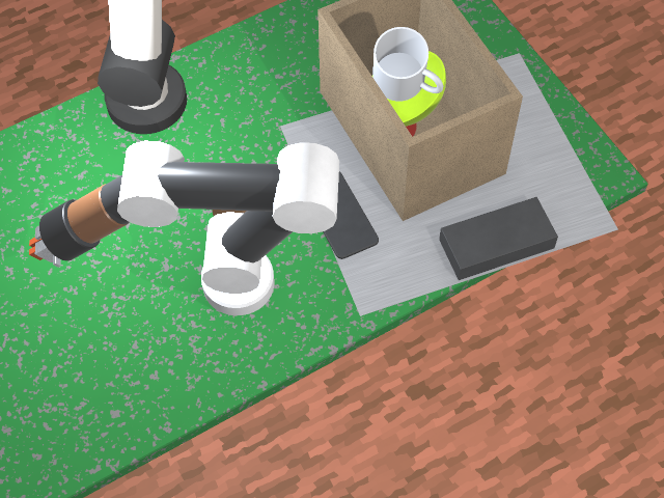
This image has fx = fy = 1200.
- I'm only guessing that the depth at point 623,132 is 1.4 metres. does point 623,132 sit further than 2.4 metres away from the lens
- Yes.
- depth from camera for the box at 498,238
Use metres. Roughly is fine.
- ~1.9 metres.
